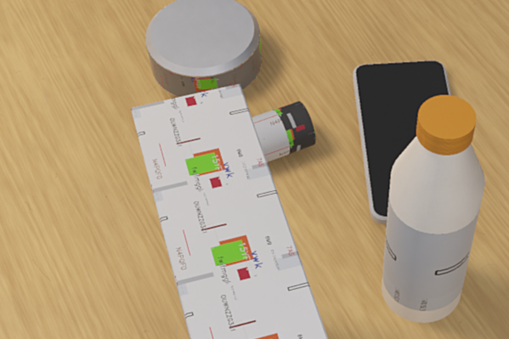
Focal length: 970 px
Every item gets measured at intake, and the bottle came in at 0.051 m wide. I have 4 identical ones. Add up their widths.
0.204 m
